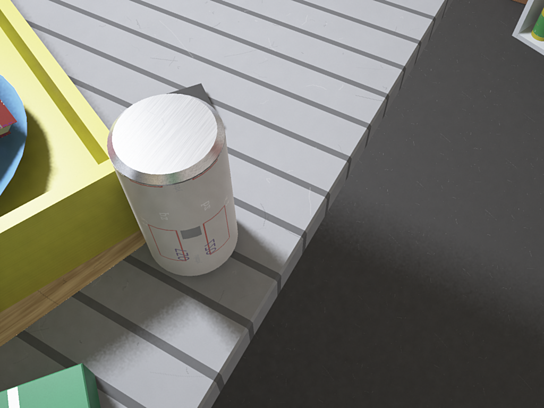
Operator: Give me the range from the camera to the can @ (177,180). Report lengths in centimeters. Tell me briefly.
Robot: Roughly 28 centimetres.
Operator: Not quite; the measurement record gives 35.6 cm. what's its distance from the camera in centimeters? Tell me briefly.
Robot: 35.6 centimetres, as you mentioned.
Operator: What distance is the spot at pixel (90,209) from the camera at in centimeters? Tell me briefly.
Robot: 44.4 centimetres.
